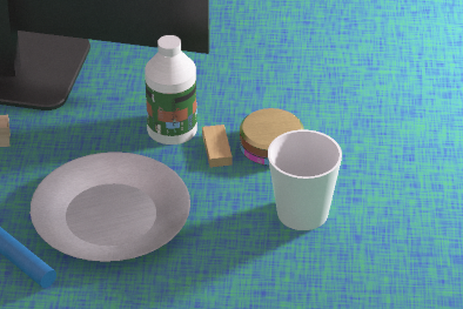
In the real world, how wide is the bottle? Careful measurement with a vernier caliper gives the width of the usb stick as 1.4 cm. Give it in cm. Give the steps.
Depth ≈ 206.1 cm
Edge pixels: (146, 90), (195, 89)
Apparent size = √((195 − 146)² + (90 − 89)²) = 49 px
Focal length ≈ 1570 px
Real size = depth × apparent size / focal length = 206.1 × 49 / 1570 = 6.4 cm
